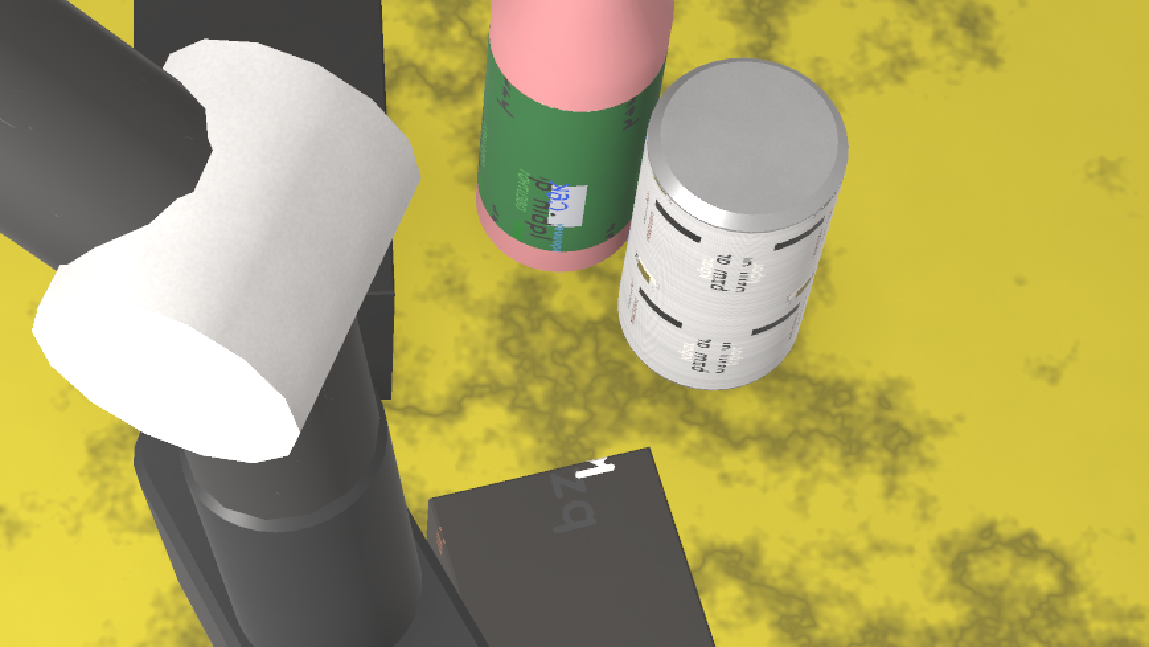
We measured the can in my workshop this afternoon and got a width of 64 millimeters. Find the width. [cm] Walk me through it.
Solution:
Actual size ~ 6.4 cm (from the question)
No estimate is needed, so the answer is 6.4 cm.
